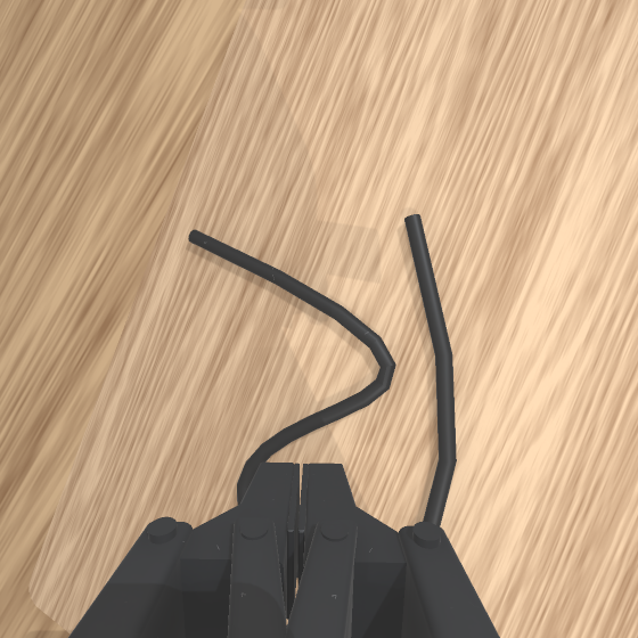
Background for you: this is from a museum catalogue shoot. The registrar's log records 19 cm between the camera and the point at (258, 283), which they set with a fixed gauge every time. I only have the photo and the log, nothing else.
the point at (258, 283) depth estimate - 19 cm.
